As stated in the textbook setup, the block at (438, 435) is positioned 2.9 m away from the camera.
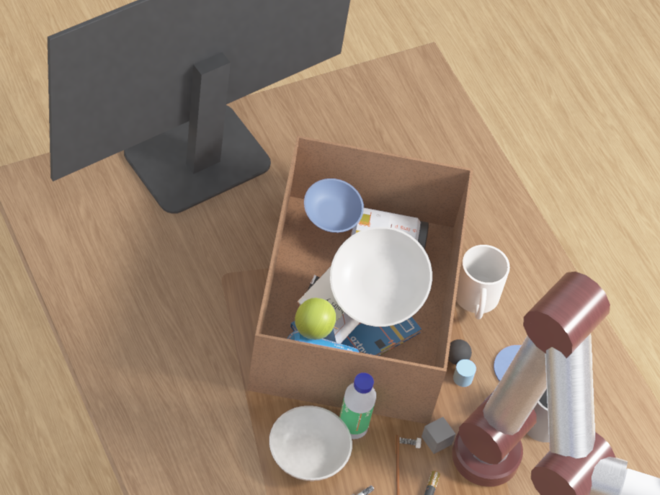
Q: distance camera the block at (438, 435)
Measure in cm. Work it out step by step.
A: Depth ≈ 290.0 cm (from the question)
There's nothing to calculate: the depth is 290.0 cm.
